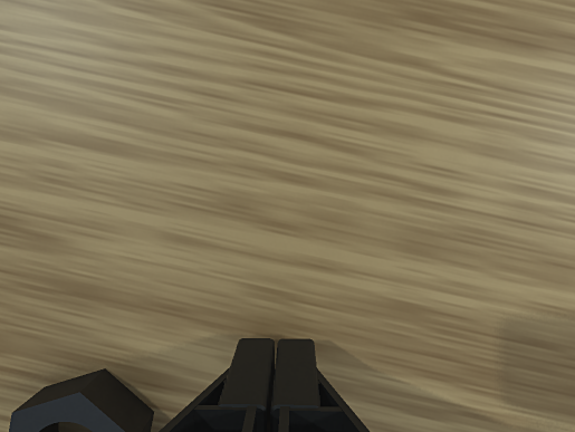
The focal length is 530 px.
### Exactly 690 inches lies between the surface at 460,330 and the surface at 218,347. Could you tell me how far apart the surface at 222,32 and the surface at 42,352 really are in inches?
4 inches.

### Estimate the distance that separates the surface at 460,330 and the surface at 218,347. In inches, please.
Roughly 2.6 inches. The 690 inches figure must have the wrong number or unit.

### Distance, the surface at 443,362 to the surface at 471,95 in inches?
2.8 inches.

